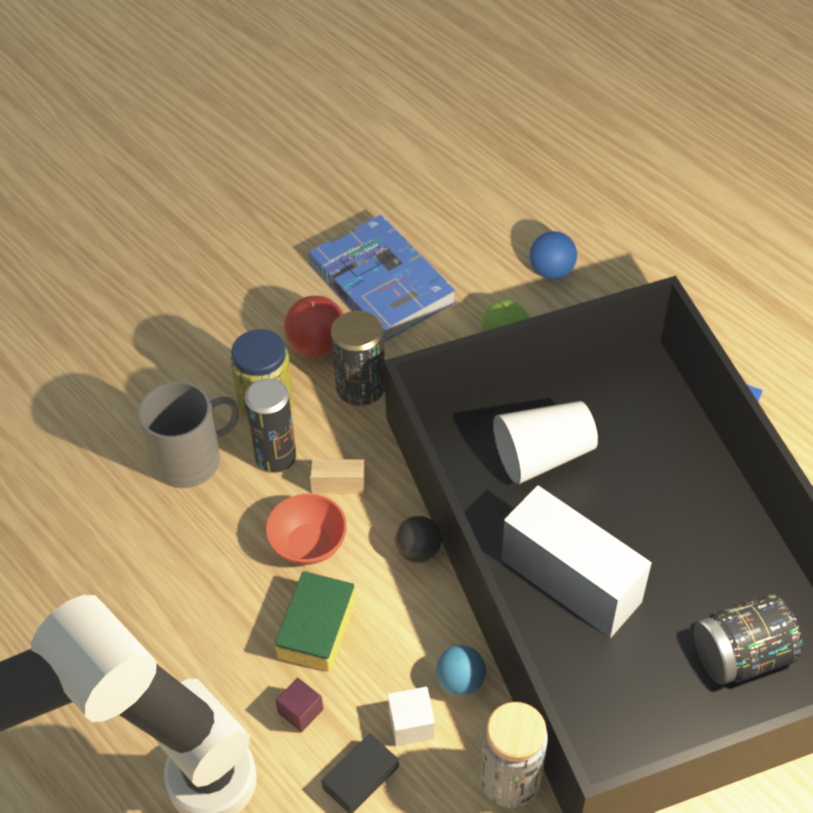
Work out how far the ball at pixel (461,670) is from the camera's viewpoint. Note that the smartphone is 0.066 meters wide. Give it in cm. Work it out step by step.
True span ≈ 5.5 cm
Edge pixels: (436, 670), (485, 670)
Span in pixels = 485 - 436 = 49 px
Focal length ≈ 1430 px
Distance = focal length × true span / span in pixels = 1430 × 5.5 / 49 = 160.5 cm
